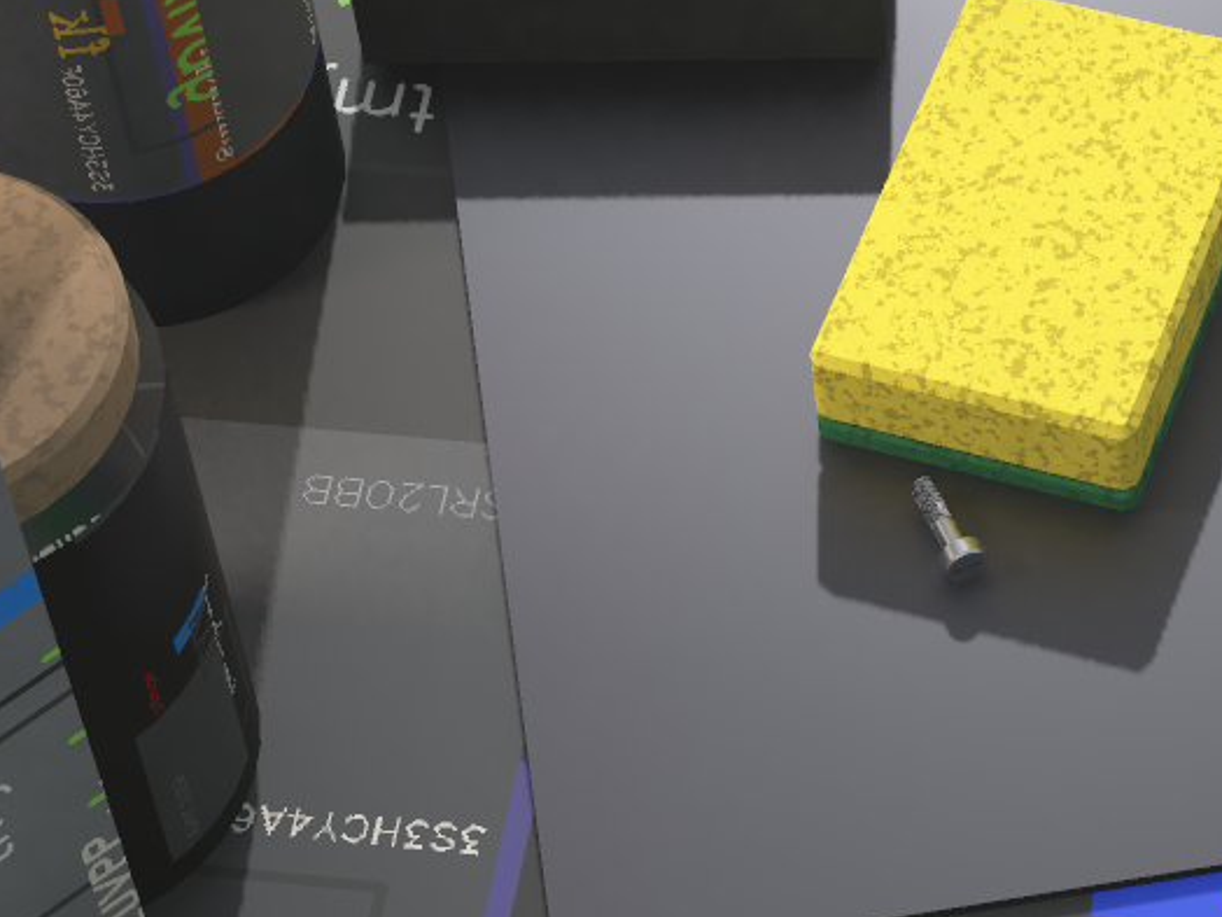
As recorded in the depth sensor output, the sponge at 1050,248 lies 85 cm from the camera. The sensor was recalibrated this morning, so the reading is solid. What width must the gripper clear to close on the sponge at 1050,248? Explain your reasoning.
Depth ~ 85.0 cm (as stated)
Edges: (887, 181), (1213, 308)
Apparent size = sqrt((1213 - 887)**2 + (308 - 181)**2) = 350 px
Focal length ~ 5390 px
Physical size = depth * apparent size / focal length = 85.0 * 350 / 5390 = 5.5 cm
